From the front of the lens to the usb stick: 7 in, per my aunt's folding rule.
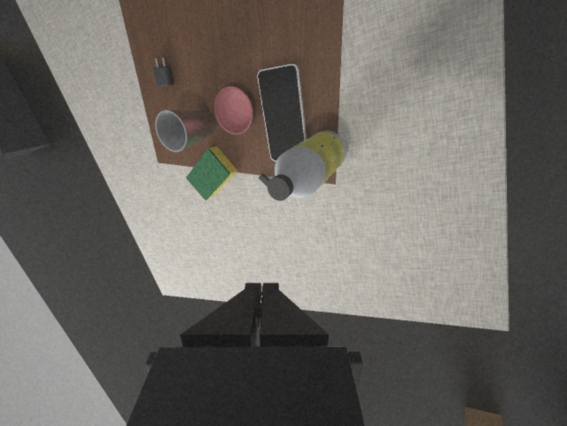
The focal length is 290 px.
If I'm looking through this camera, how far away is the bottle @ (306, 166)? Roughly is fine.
14 in.
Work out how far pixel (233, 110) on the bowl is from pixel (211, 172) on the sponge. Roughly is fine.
5 in.
